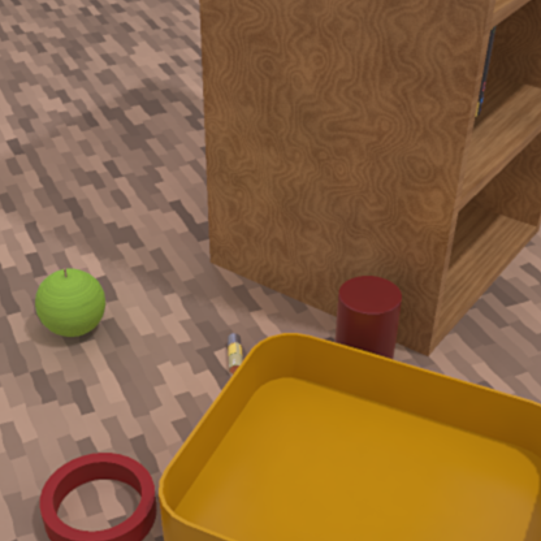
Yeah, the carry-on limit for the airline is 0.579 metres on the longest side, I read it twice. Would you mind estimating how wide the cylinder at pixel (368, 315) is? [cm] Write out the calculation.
Depth ≈ 84.5 cm
Opposite edges: (337, 311), (399, 320)
Size in the image = √((399 - 337)² + (320 - 311)²) = 63 px
Focal length ≈ 880 px
True size = depth · size in the image / focal length = 84.5 · 63 / 880 = 6.0 cm
